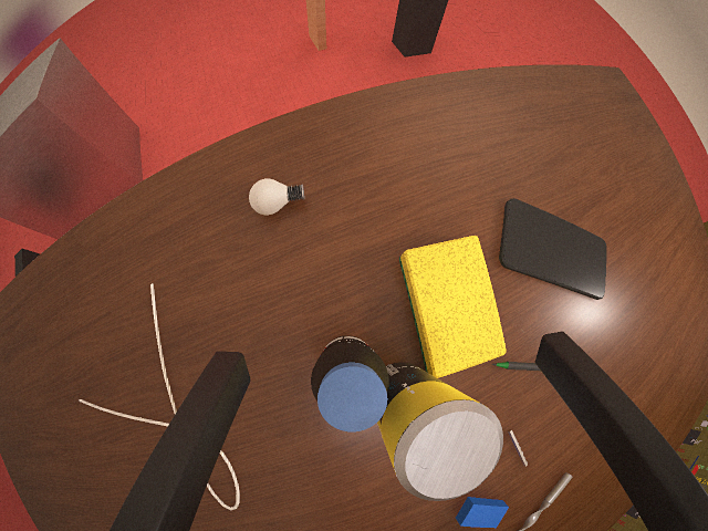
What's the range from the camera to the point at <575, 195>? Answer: 28.2 cm
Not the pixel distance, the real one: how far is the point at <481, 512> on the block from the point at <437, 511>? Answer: 4.5 cm
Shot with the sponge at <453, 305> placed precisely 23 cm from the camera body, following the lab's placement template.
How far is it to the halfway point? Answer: 11.5 cm
